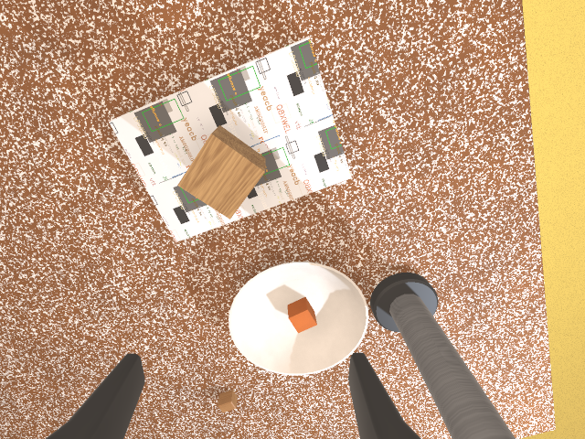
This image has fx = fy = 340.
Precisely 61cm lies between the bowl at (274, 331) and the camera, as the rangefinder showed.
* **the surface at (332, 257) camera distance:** 57.3cm
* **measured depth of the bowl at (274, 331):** 61cm
